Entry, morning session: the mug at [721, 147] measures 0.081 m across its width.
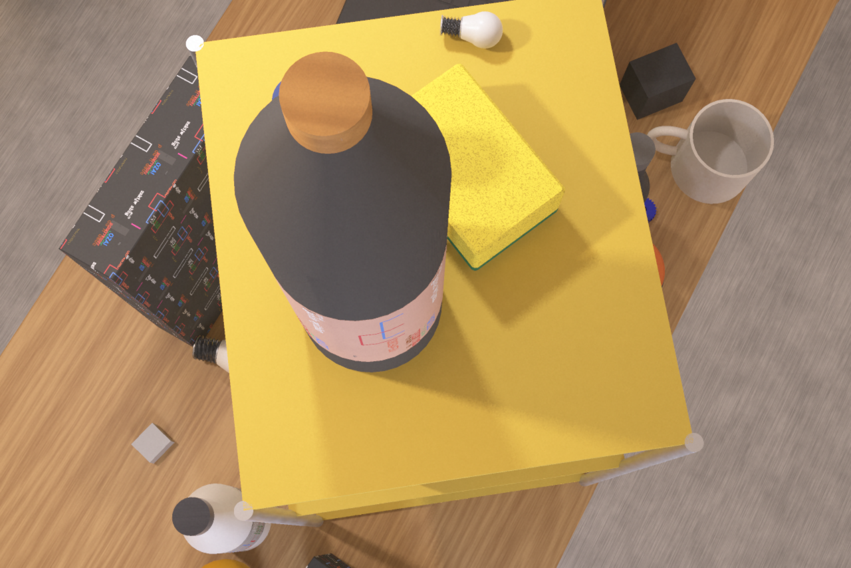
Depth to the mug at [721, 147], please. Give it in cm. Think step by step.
True size = 8.1 cm (as stated)
Opposite edges: (672, 174), (768, 122)
Size in the image = sqrt((768 - 672)^2 + (174 - 122)^2) = 109 px
Focal length ≈ 1030 px
Depth = focal length * true size / size in the image = 1030 * 8.1 / 109 = 76.5 cm
